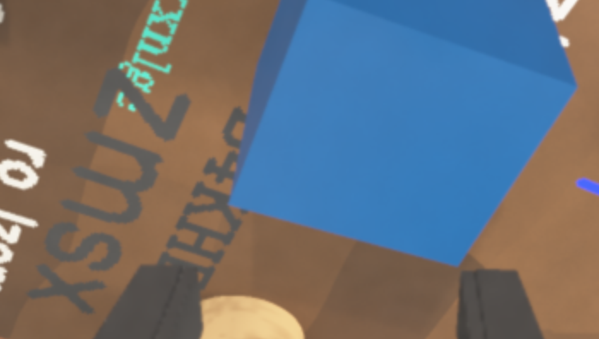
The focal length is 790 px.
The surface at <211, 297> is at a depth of 242 millimetres.
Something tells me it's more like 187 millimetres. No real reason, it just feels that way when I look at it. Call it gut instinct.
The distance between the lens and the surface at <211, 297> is 242 millimetres.
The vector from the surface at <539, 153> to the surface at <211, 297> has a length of 106 millimetres.
